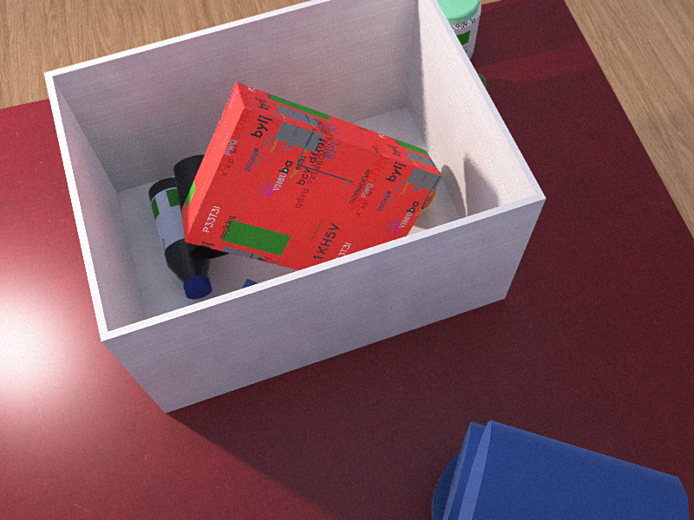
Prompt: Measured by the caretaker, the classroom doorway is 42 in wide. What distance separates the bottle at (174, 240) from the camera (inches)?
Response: It's 33.2 in away.

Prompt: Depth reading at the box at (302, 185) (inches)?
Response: That's 28.9 in.

